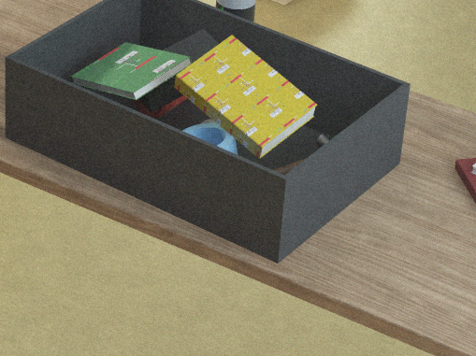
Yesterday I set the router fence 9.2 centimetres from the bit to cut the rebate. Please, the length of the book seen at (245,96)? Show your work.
Distance ~ 335.7 cm
Endpoints: (200, 57), (291, 134)
Span in pixels = sqrt((291 - 200)**2 + (134 - 57)**2) = 119 px
Focal length ~ 1930 px
True span = distance * span in pixels / focal length = 335.7 * 119 / 1930 = 20.7 cm
